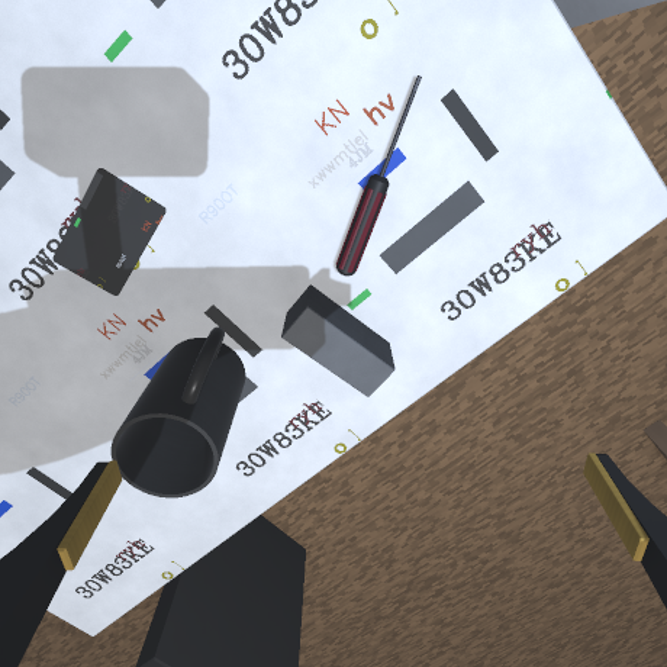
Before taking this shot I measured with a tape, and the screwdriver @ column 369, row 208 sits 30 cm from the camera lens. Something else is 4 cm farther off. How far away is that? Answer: That would be 34 cm.
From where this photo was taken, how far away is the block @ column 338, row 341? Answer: 31.2 cm.
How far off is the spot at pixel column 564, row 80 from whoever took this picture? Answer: The depth is 27.9 cm.
